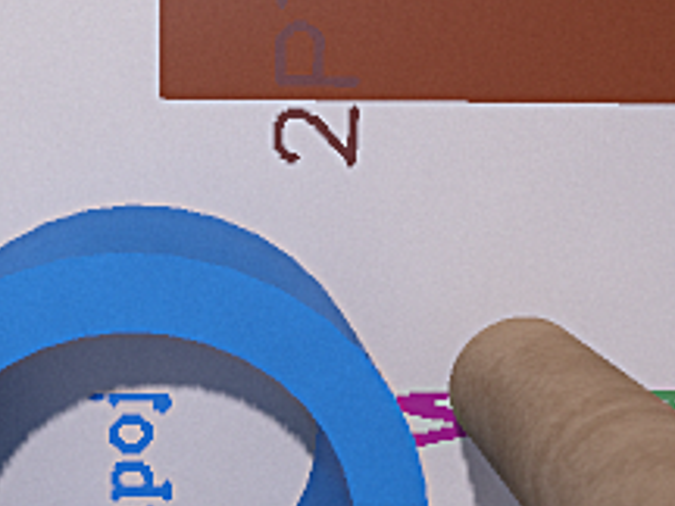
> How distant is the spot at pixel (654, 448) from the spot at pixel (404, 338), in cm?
Roughly 7.3 cm in a straight line.
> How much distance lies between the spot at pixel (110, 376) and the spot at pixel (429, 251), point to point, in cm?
7.2 cm or so.
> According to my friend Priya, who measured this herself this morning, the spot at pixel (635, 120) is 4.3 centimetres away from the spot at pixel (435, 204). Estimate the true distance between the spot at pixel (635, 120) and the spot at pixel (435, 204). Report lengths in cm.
It comes to 4.3 cm.
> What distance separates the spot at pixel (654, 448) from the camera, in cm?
That's 14.6 cm.
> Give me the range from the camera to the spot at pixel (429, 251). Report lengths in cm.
20.7 cm.
